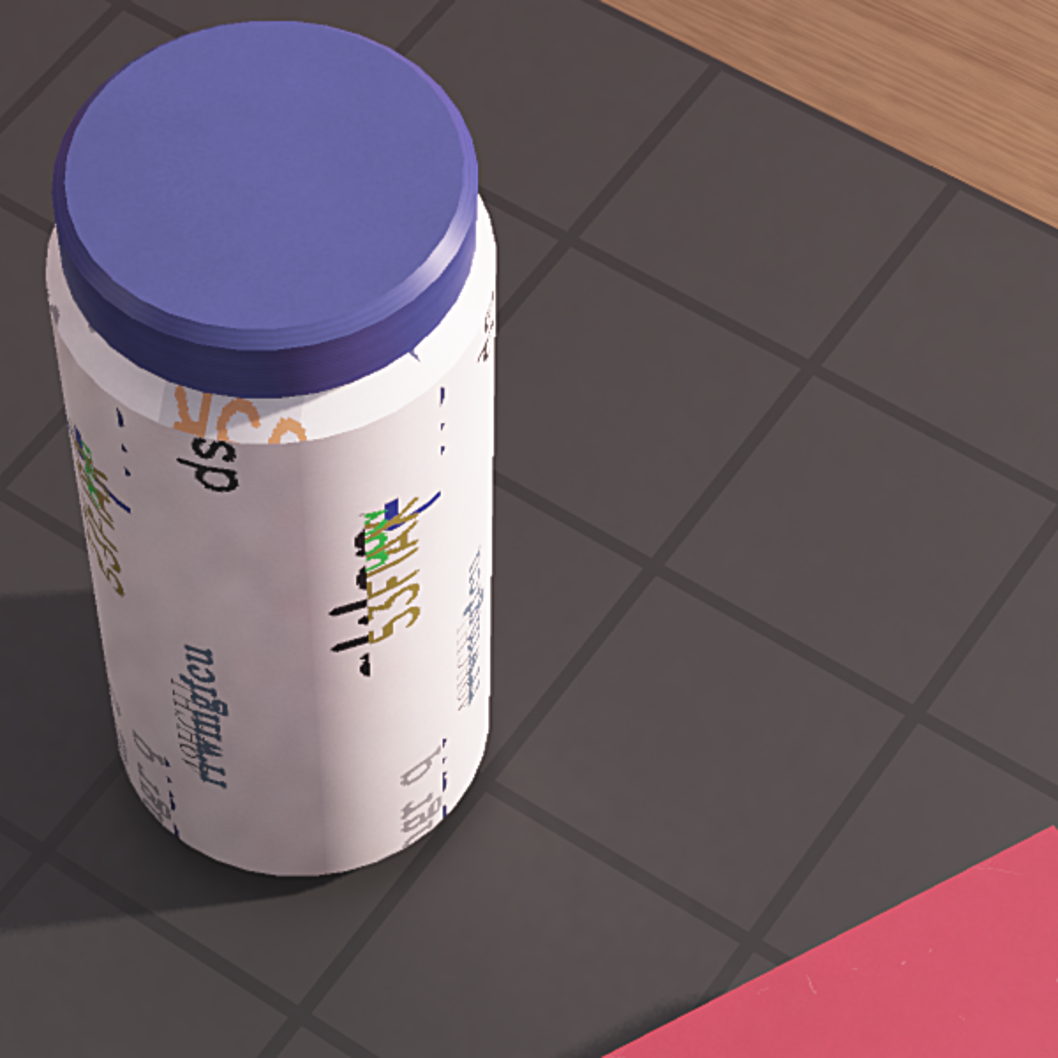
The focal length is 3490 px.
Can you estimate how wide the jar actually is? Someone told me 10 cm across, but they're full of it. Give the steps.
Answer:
Depth ~ 51.4 cm
Endpoints: (73, 448), (491, 448)
Span in pixels = 491 - 73 = 418 px
Real span = depth * span in pixels / focal length = 51.4 * 418 / 3490 = 6.2 cm
